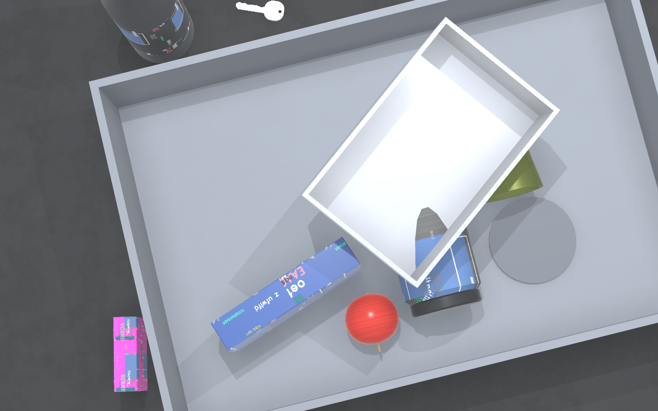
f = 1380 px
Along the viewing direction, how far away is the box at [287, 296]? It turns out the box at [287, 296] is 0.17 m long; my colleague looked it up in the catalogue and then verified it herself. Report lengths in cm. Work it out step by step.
Real span = 17.0 cm, as given
Endpoints: (221, 339), (352, 252)
Span in pixels = sqrt((352 - 221)^2 + (339 - 252)^2) = 157 px
Distance from the camera = focal length * real span / span in pixels = 1380 * 17.0 / 157 = 149.4 cm
